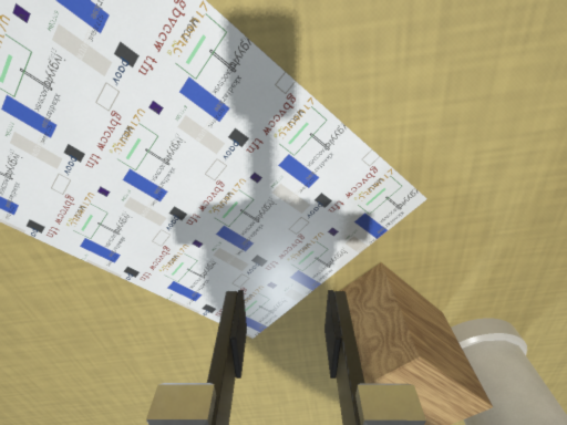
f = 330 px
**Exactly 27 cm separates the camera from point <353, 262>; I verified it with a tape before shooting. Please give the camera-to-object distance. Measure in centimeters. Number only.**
27

